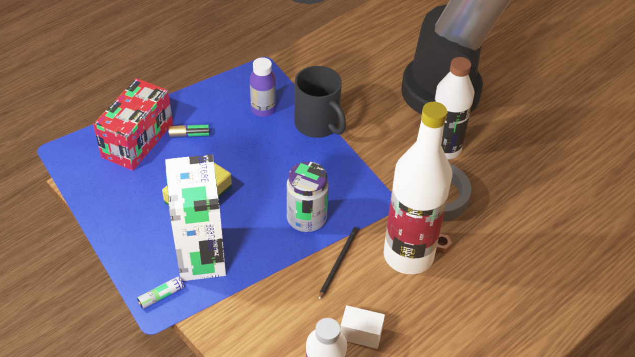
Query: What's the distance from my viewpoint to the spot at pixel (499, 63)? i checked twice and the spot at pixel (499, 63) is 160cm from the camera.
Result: 160cm.
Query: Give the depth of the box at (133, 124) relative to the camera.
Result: 136.4cm.
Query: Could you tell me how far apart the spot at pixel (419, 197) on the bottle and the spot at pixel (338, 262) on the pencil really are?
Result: 19.6cm.
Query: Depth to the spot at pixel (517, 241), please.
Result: 133.7cm.
